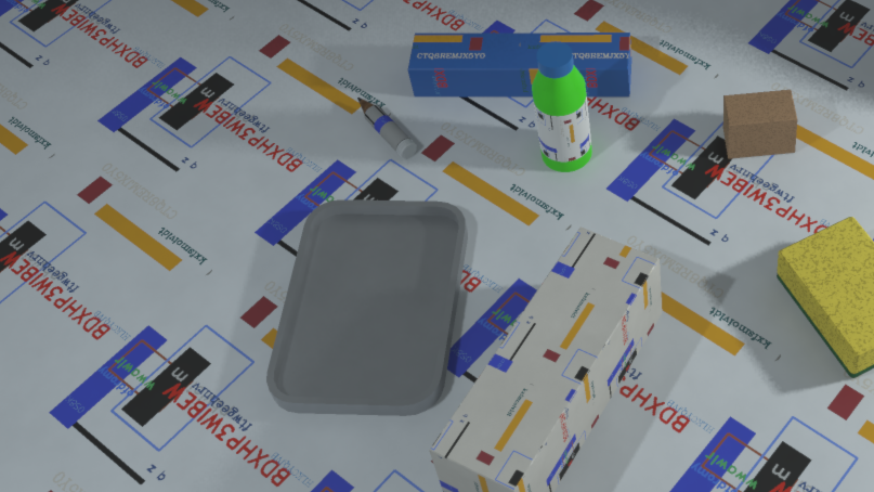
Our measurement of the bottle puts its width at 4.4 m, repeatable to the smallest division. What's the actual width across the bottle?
Roughly 4.4 cm. The 4.4 m figure must have the wrong number or unit.
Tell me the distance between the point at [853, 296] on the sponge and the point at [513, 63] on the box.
Approx. 38.6 cm
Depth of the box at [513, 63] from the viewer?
Approx. 127.3 cm
